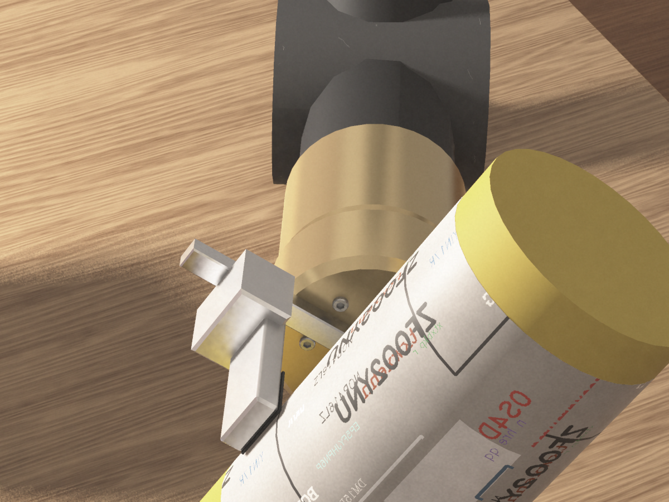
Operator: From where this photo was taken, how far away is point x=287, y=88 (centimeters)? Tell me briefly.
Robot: The camera is 75.5 cm from point x=287, y=88.
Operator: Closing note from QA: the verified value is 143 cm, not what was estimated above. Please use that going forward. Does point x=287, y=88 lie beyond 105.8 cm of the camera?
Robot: yes
